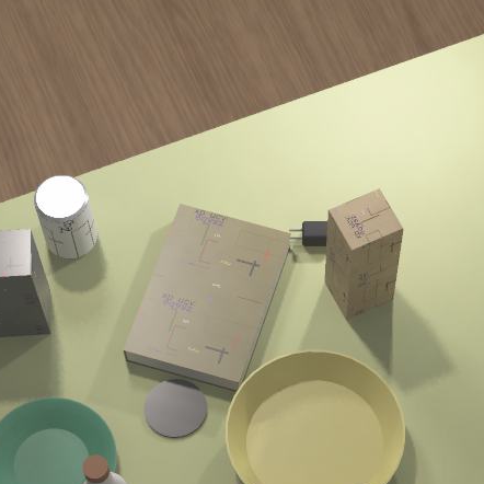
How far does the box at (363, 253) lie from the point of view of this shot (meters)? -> 1.9
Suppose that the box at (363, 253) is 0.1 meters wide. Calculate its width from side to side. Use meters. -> 0.1
